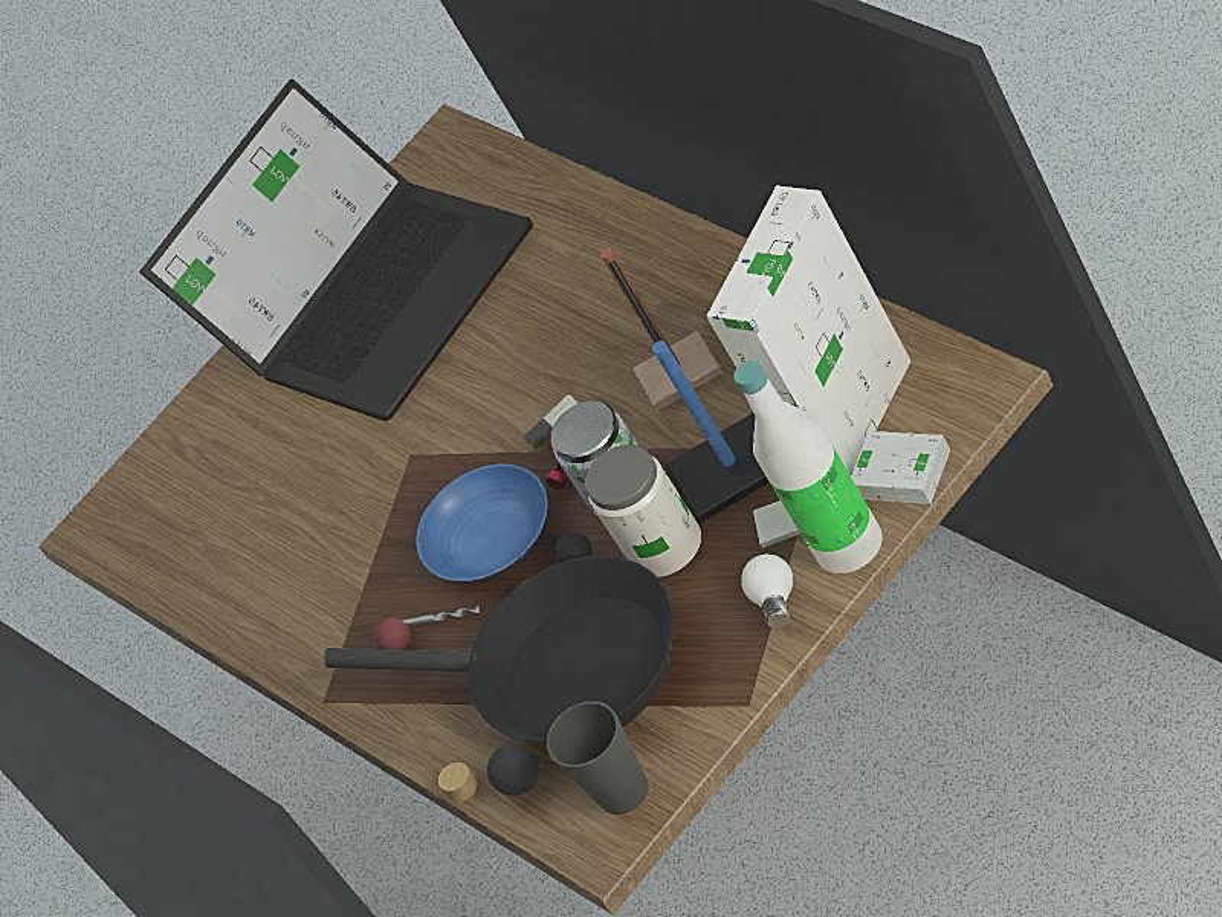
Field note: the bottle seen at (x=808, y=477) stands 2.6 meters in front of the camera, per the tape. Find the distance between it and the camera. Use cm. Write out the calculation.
Distance = 260.0 cm, as given
So the depth is 260.0 cm.
